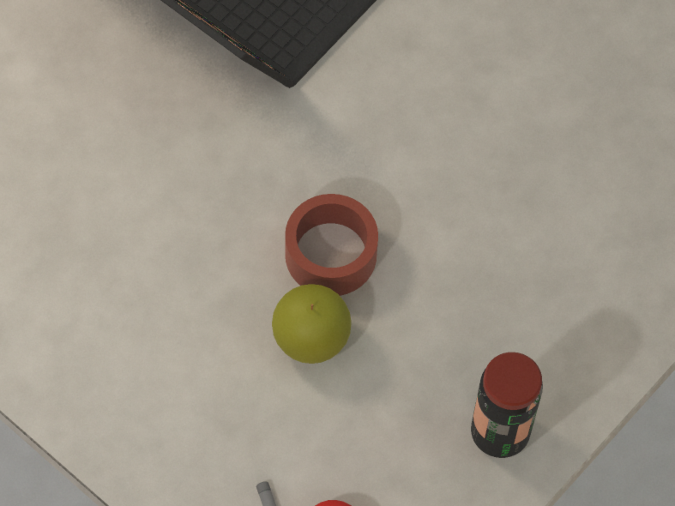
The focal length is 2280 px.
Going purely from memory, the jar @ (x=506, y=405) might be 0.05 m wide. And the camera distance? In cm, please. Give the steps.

True size ≈ 5.9 cm
Edge pixels: (477, 398), (536, 410)
Size in the image = √((536 - 477)² + (410 - 398)²) = 60 px
Depth = focal length · true size / size in the image = 2280 · 5.9 / 60 = 224.2 cm
